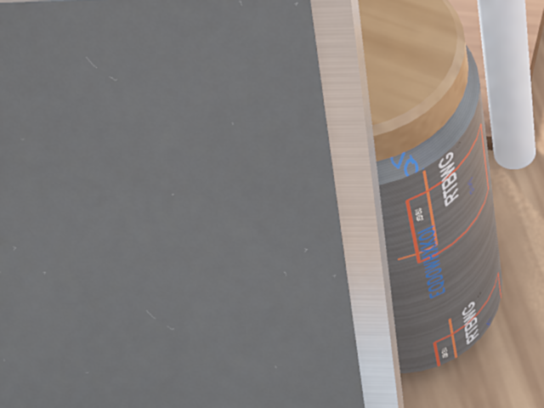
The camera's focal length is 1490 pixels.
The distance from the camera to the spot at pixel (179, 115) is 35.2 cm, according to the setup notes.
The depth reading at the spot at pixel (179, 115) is 35.2 cm.
